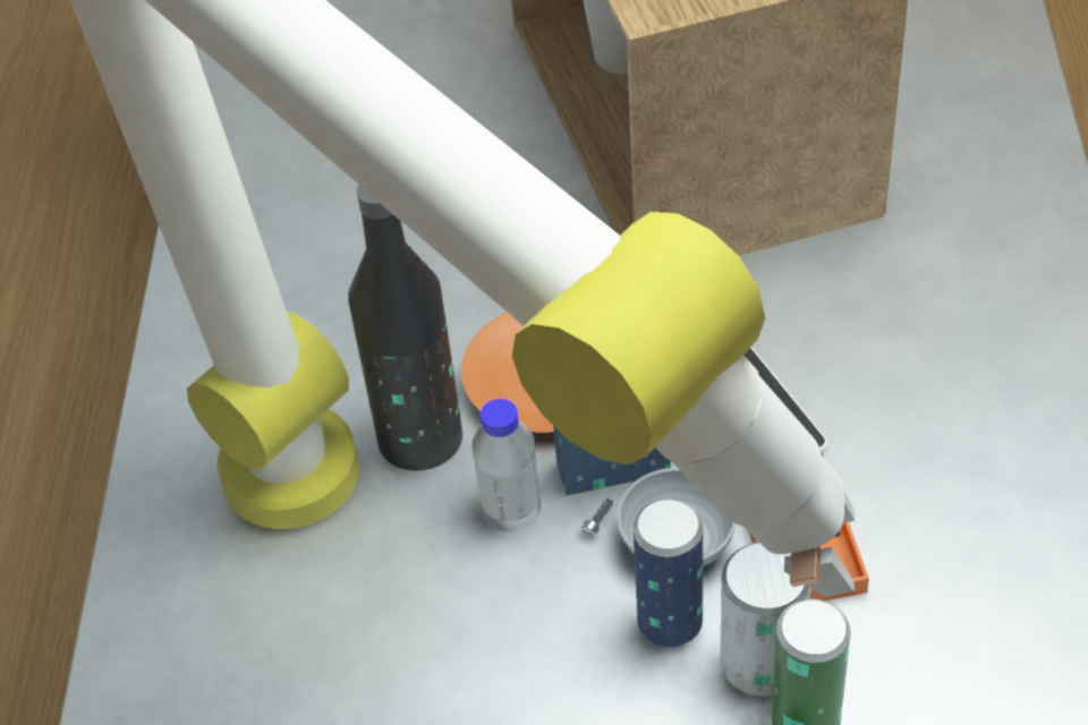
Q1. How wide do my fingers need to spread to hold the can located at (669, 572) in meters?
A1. 0.05m

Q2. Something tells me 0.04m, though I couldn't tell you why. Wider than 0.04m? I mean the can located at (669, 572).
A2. Yes

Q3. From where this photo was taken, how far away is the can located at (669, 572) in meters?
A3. 1.41m

